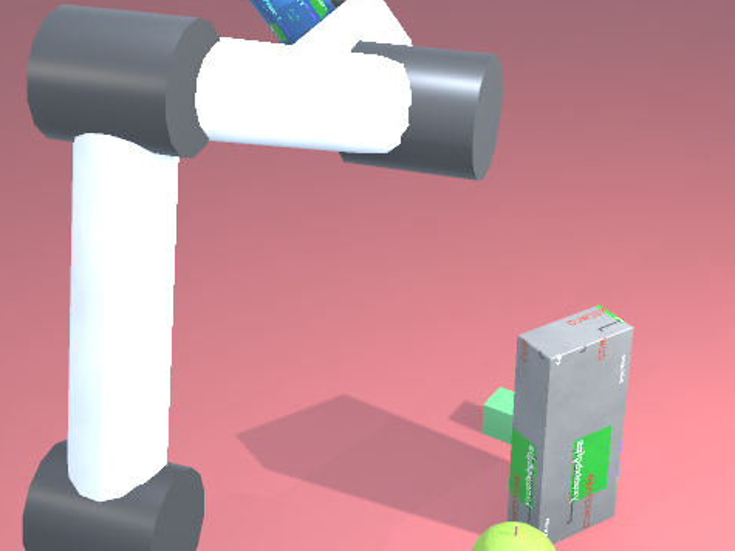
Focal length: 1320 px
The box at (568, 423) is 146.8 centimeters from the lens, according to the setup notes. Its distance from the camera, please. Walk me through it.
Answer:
Depth ≈ 146.8 cm, as given
So the depth is 146.8 cm.
